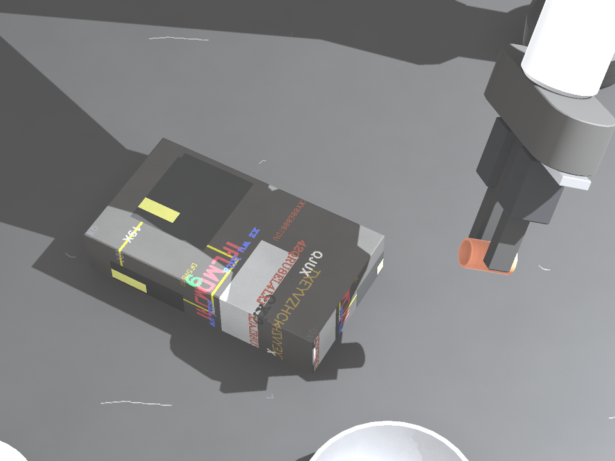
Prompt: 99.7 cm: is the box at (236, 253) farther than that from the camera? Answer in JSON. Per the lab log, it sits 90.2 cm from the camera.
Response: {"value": false}

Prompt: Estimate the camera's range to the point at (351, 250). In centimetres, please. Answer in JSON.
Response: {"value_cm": 90.4}

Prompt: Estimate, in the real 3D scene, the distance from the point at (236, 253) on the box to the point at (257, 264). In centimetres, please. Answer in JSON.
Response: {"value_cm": 1.5}

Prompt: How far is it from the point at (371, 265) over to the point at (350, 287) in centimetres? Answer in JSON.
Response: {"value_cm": 2.8}

